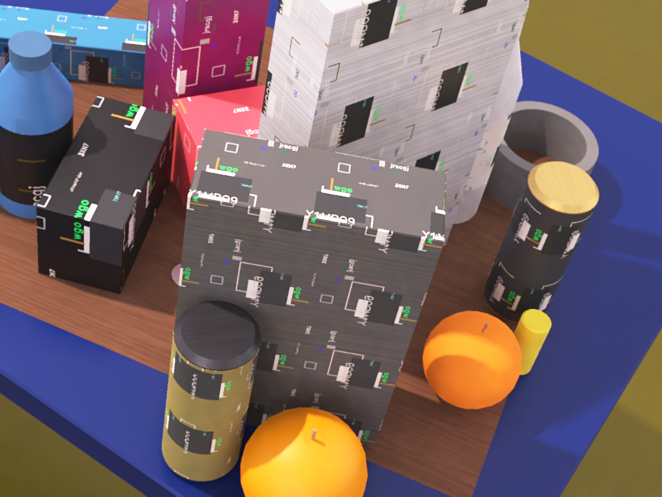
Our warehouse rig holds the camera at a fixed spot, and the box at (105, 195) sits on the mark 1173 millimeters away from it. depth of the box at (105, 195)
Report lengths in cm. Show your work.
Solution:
Depth ≈ 117.3 cm (as stated)
There's nothing to calculate: the depth is 117.3 cm.
